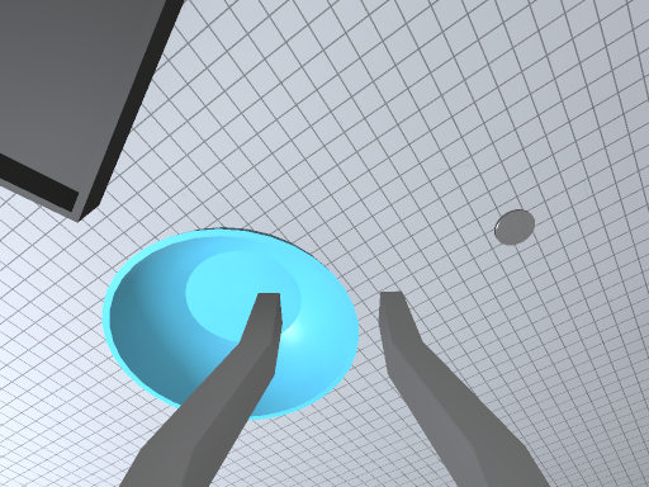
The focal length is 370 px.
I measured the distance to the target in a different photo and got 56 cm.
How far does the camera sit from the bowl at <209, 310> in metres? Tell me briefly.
Estimated at 0.195 meters.
